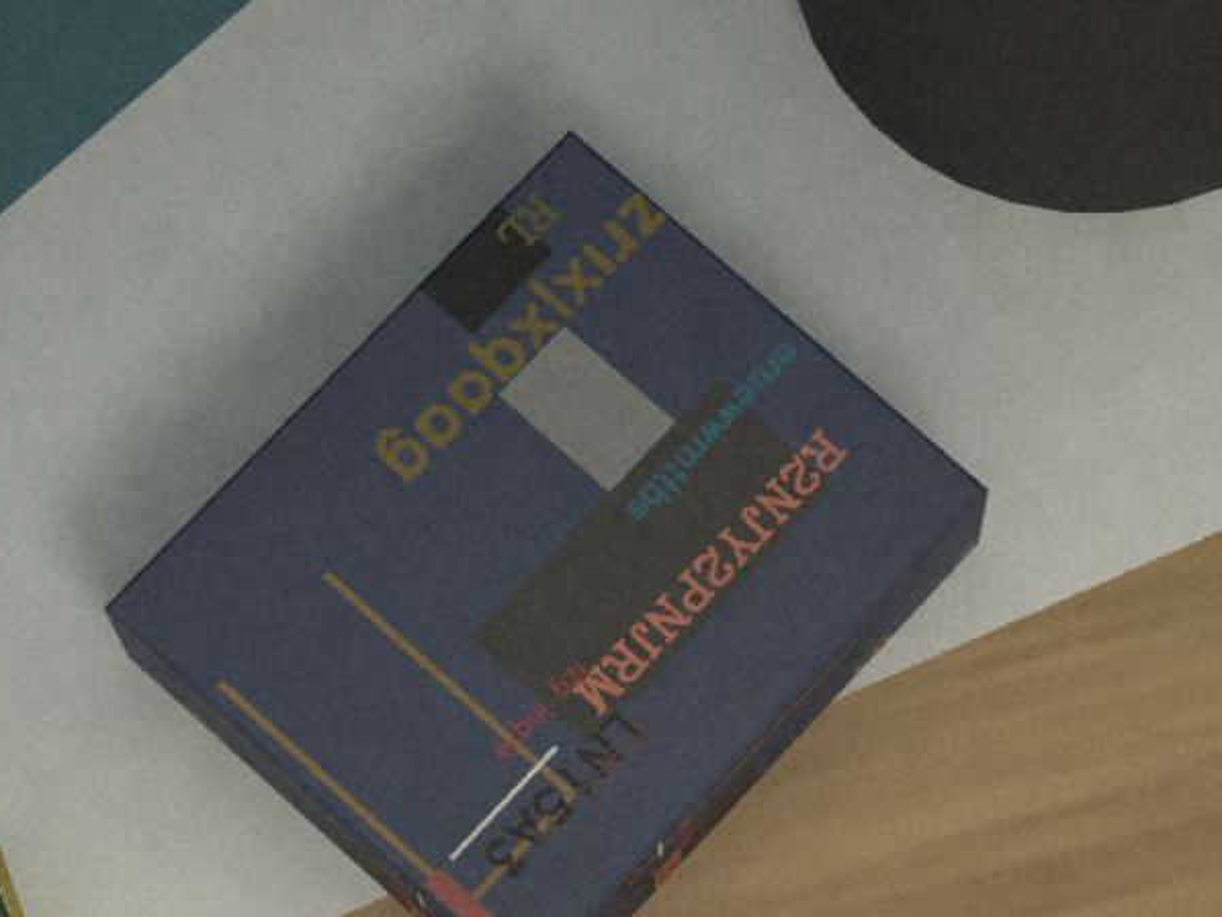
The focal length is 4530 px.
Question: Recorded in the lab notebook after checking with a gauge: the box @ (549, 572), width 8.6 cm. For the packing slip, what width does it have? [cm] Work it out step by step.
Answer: True size = 8.6 cm (your figure)
No estimate is needed, so the answer is 8.6 cm.
